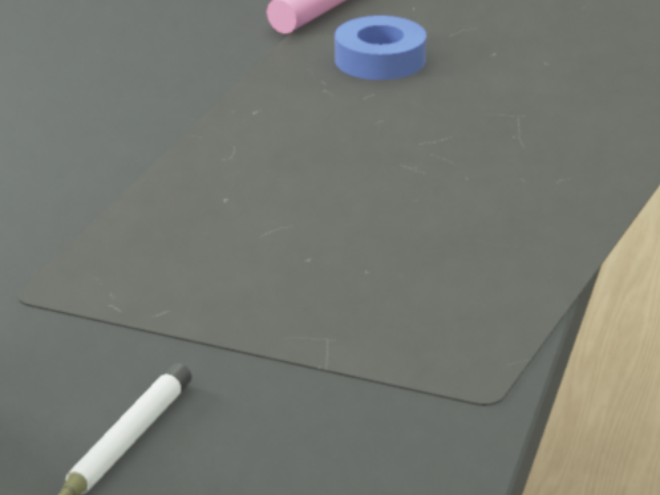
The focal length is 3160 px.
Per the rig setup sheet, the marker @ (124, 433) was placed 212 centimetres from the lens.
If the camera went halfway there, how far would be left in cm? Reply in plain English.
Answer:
It works out to 106 centimetres.
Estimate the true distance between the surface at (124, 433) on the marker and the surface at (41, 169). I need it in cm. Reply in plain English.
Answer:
A string stretched from the surface at (124, 433) on the marker to the surface at (41, 169) would measure 43 centimetres.
